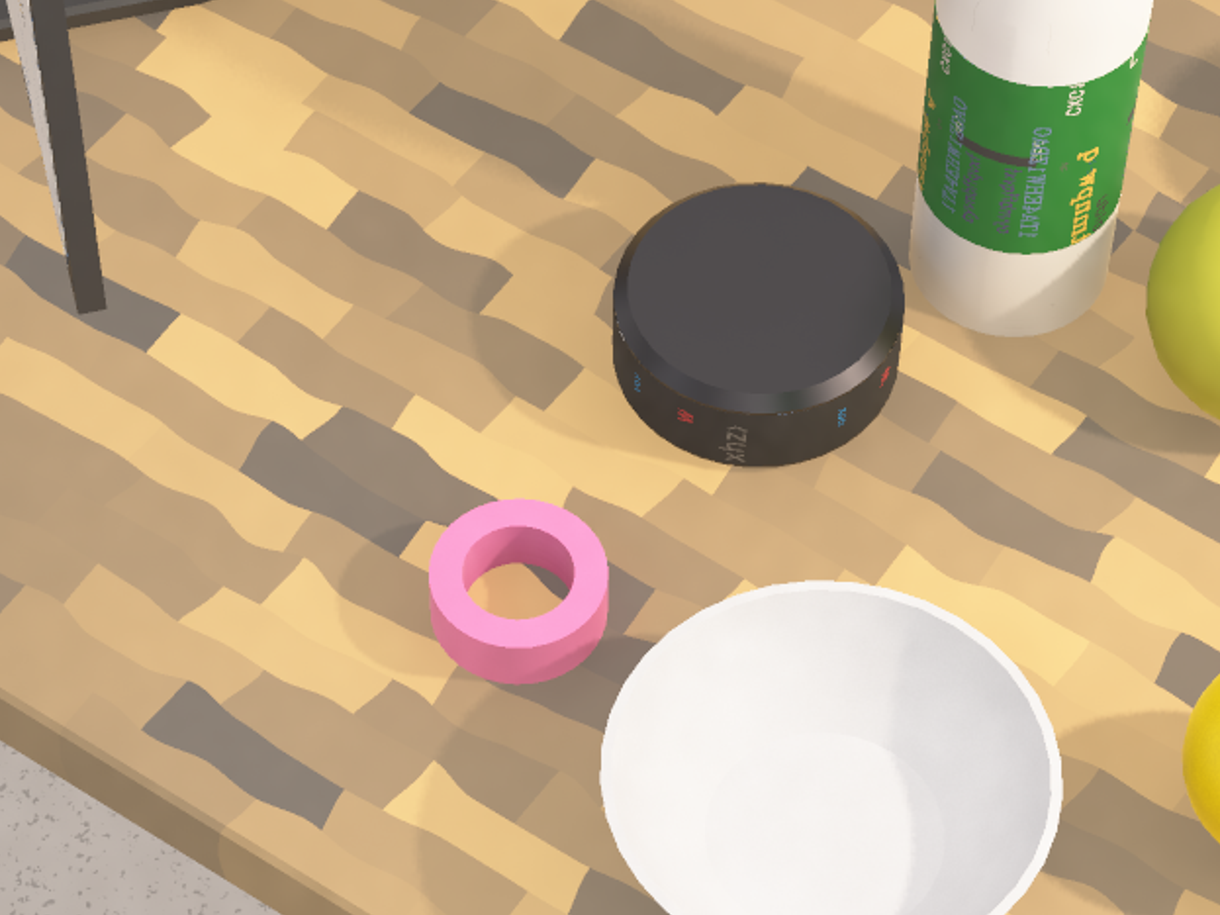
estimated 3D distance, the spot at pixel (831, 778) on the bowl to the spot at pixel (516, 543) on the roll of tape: 12 cm
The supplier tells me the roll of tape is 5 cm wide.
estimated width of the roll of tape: 5 cm
